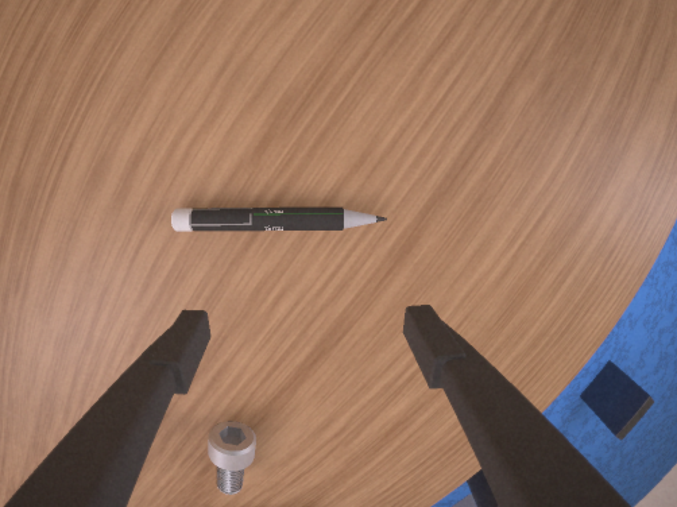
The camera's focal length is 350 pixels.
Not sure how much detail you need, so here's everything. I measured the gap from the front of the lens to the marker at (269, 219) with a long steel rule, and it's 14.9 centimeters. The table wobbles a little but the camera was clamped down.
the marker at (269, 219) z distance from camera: 14.9 centimeters.
